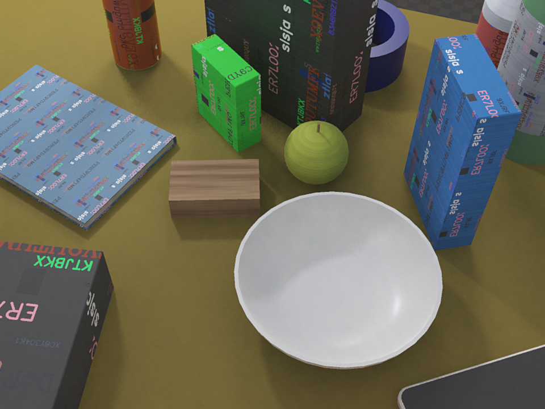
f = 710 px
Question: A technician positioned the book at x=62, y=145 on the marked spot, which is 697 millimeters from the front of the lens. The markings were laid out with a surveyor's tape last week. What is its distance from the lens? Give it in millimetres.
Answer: 697 millimetres.

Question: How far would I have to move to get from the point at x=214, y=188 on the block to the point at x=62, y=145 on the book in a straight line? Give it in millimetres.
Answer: Around 168 millimetres.

